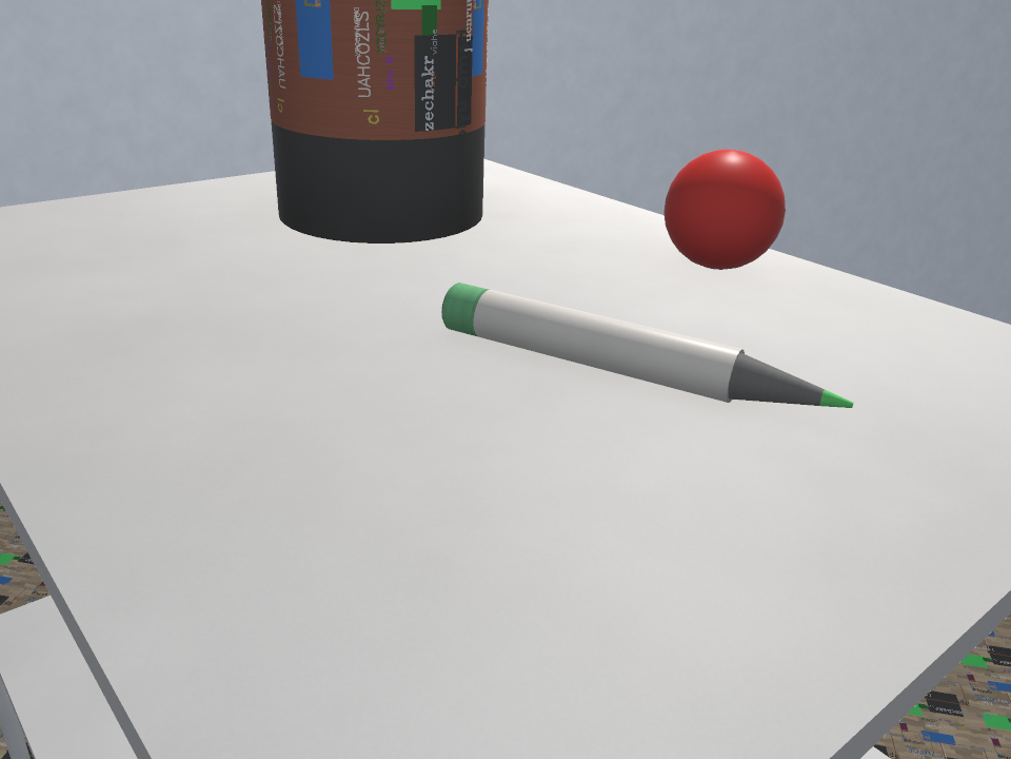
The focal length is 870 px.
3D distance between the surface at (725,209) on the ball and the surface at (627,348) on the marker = 94 millimeters
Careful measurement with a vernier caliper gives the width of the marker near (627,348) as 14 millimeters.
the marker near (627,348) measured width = 14 millimeters
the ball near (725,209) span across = 42 millimeters
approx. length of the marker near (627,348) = 117 millimeters
